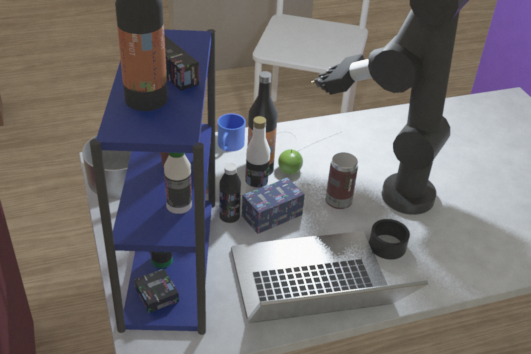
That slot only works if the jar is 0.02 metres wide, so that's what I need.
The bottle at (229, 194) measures 0.05 metres across.
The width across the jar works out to 0.07 metres.
